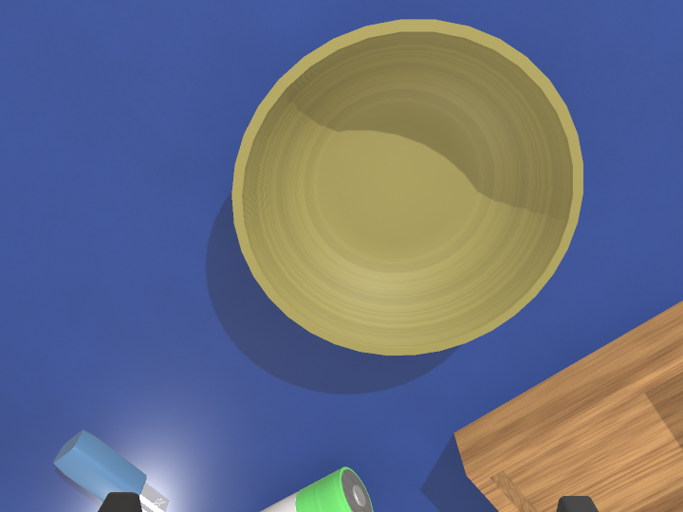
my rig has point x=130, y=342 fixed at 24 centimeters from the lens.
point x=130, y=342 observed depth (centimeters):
24
